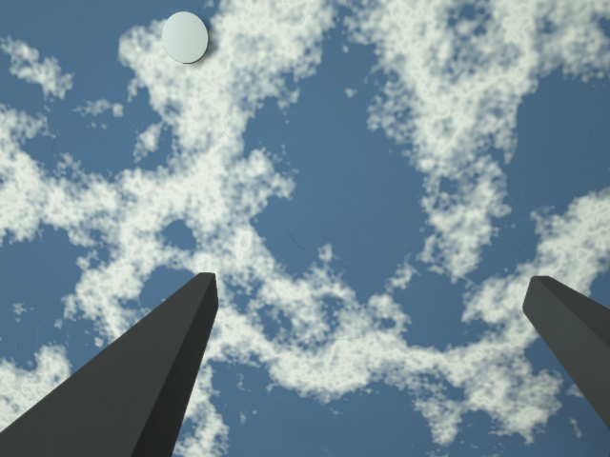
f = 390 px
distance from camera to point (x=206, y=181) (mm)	230
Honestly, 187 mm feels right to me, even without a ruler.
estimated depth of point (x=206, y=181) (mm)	230
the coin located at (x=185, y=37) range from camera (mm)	210
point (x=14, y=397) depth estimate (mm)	282
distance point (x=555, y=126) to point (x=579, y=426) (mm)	188
